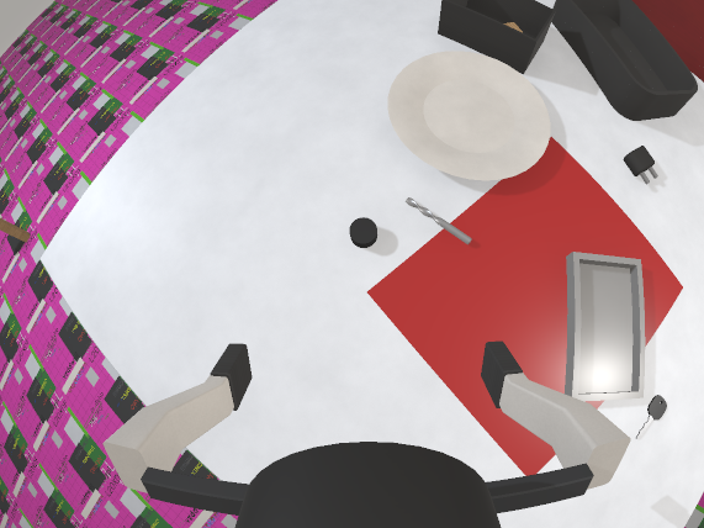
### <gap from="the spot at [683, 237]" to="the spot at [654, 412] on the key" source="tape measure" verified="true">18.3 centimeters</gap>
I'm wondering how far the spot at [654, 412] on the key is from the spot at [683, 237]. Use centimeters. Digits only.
18.3

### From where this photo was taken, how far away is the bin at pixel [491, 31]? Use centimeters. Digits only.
32.2

